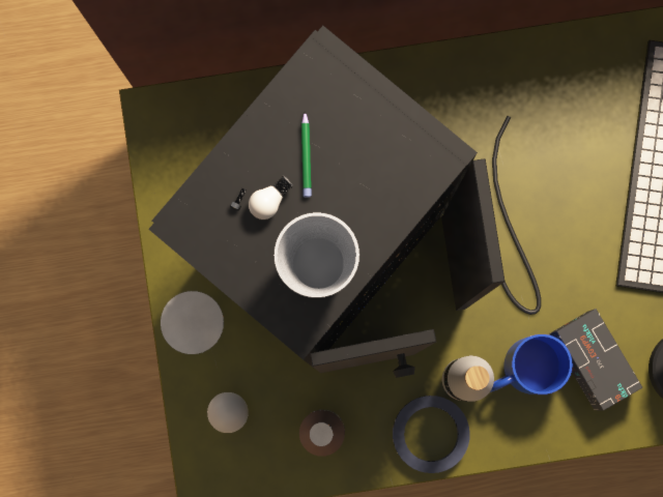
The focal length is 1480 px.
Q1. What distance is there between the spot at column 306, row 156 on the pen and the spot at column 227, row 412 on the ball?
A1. 1.9 ft

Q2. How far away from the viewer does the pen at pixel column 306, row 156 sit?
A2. 5.2 ft

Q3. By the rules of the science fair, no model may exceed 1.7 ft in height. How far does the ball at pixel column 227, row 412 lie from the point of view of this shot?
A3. 6.7 ft

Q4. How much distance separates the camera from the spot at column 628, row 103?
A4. 7 ft

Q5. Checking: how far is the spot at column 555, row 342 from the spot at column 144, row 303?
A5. 3.3 ft

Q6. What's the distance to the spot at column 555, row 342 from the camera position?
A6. 6.6 ft

